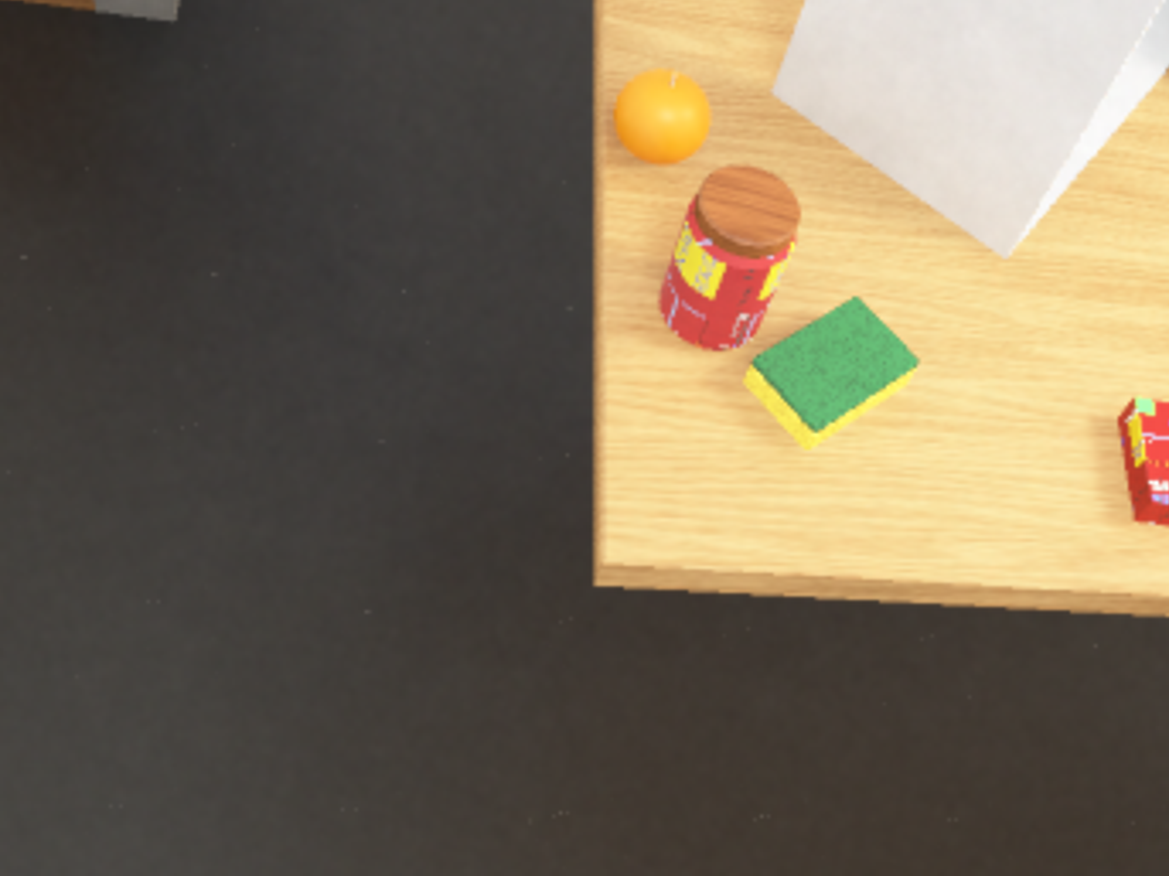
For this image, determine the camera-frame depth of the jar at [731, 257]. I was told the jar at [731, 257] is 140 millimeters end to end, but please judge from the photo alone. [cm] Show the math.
Actual size ≈ 11.4 cm
Edge pixels: (701, 347), (759, 172)
Apparent size = sqrt((759 - 701)^2 + (347 - 172)^2) = 184 px
Focal length ≈ 1580 px
Depth = focal length * actual size / apparent size = 1580 * 11.4 / 184 = 97.9 cm
